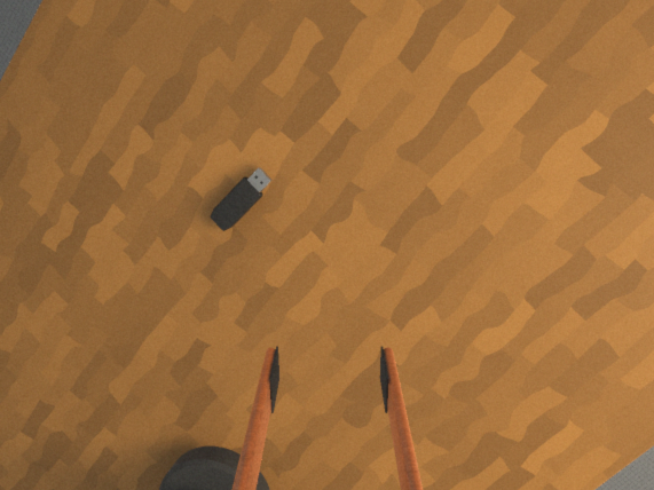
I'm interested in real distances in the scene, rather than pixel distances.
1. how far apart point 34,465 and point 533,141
My estimate is 48.1 cm.
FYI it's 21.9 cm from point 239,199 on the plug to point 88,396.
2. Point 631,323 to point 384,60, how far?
Straight line: 22.8 cm.
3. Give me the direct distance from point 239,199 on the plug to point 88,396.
Based on your figure, 21.9 cm.
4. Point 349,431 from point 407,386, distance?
I get 5.8 cm.
